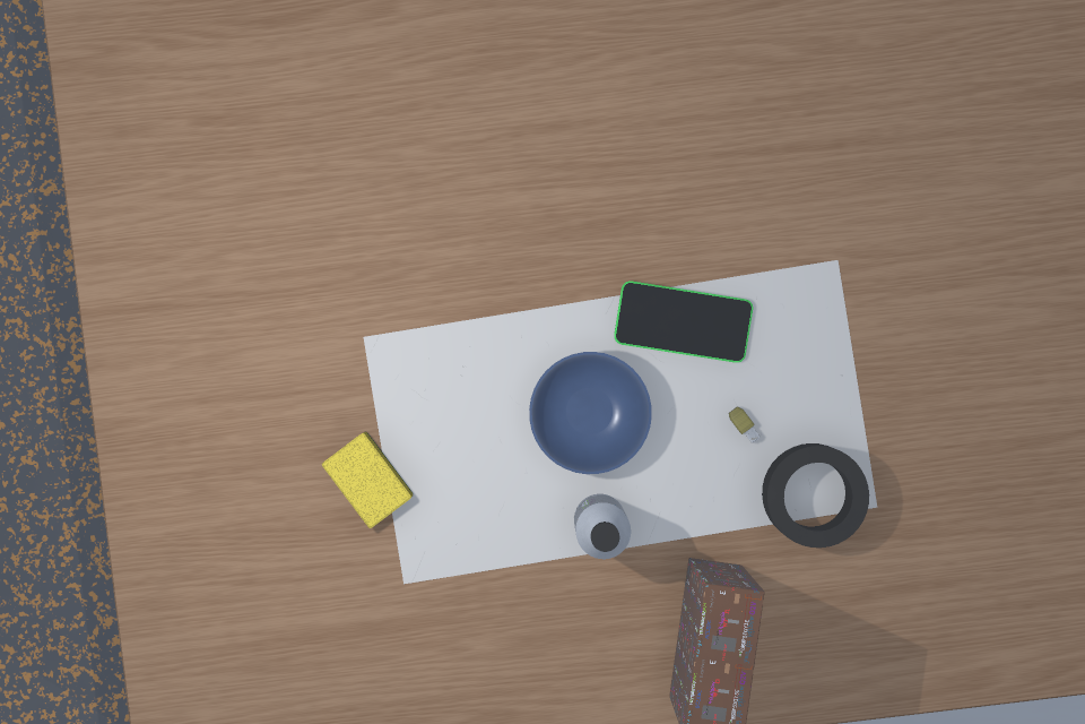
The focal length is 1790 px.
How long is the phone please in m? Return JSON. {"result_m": 0.15}
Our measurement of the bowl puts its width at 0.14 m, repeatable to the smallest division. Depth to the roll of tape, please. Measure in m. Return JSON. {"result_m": 2.05}
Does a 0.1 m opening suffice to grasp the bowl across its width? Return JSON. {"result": false}
